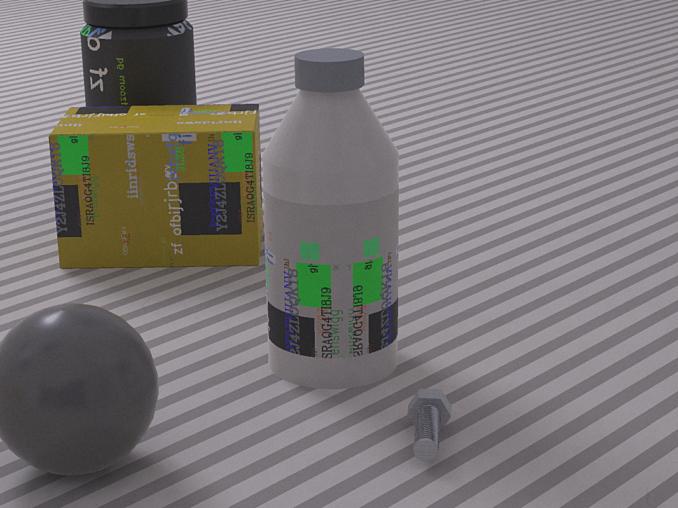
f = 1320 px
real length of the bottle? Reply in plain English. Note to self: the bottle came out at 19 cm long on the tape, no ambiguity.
The true length of the bottle, not its pixel size, is 19 cm.
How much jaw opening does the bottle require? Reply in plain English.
The span of the bottle from edge to edge is 7 cm.
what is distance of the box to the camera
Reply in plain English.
The camera sees the box at a depth of 92 cm.
